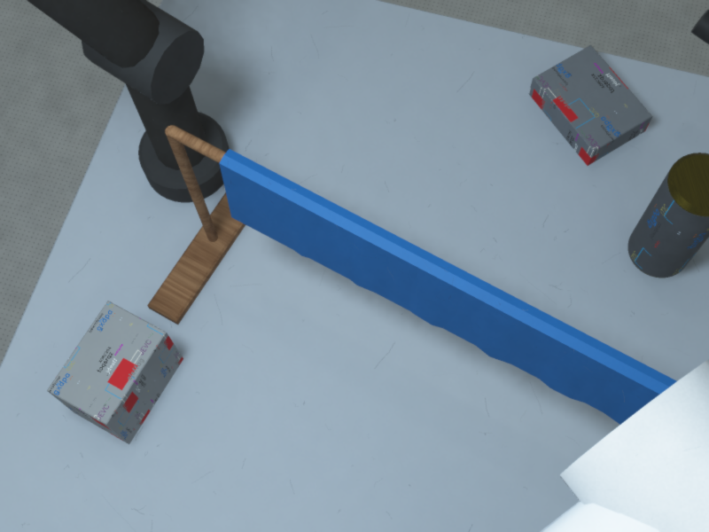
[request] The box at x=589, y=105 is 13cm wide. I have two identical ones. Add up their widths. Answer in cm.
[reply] 26cm
